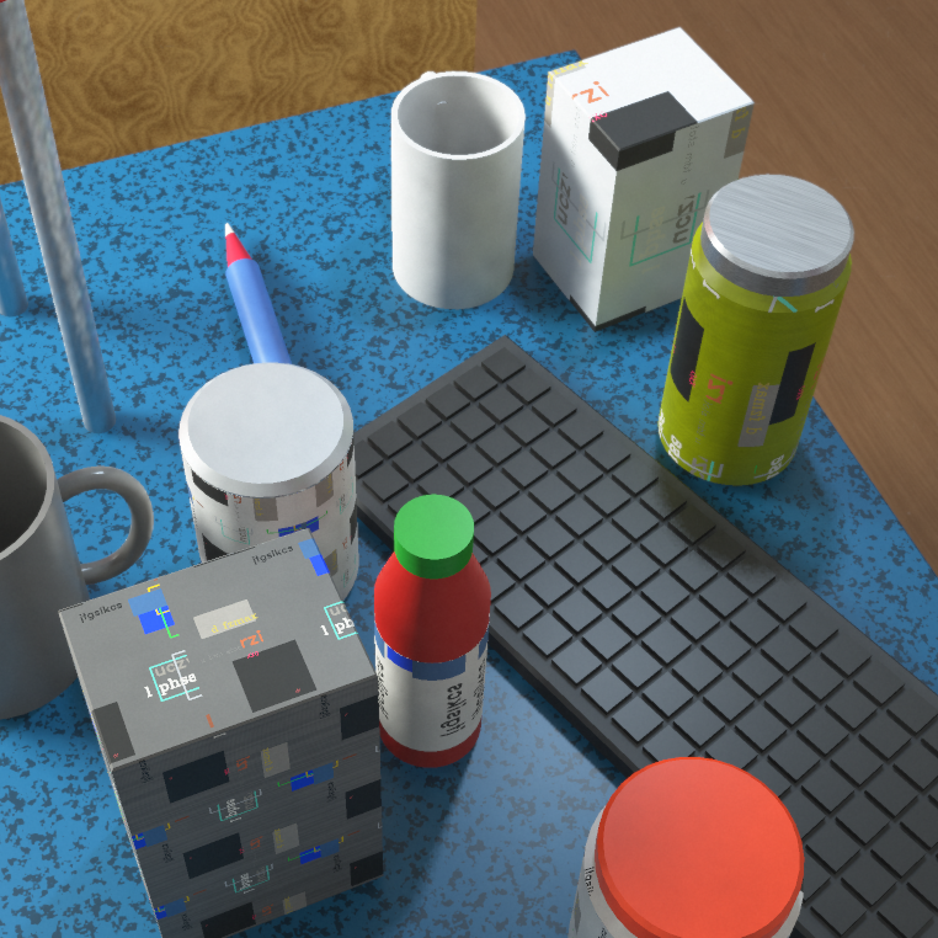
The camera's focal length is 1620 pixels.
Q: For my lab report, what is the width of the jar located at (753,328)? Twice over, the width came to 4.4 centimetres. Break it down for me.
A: Real size ≈ 4.4 cm, as given
No estimate is needed, so the answer is 4.4 cm.
